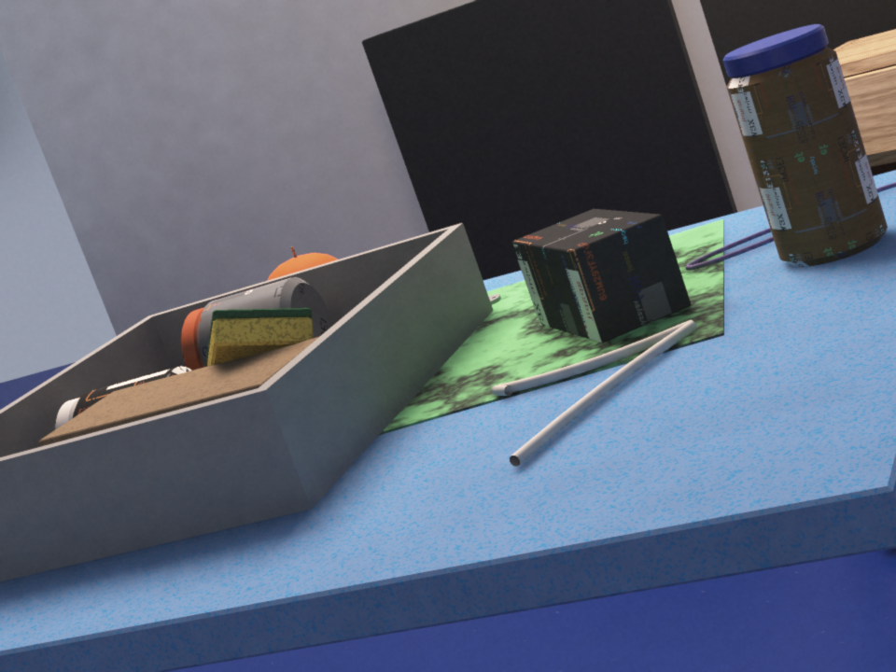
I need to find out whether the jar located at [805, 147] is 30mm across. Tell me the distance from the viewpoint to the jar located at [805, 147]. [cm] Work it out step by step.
Real span: about 7.3 cm
Edges: (750, 164), (859, 131)
Apparent span = sqrt((859 - 750)^2 + (164 - 131)^2) = 114 px
Focal length: about 1610 px
Depth = focal length * real span / apparent span = 1610 * 7.3 / 114 = 103.1 cm
